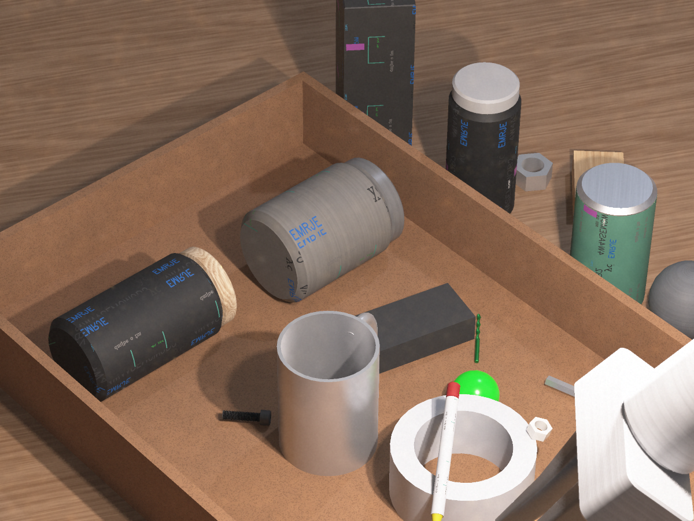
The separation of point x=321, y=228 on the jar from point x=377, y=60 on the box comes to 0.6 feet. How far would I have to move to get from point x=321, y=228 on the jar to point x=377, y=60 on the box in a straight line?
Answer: 0.6 feet
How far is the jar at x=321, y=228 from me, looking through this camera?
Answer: 5.8 feet
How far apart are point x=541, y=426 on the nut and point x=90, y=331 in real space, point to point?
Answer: 1.1 feet
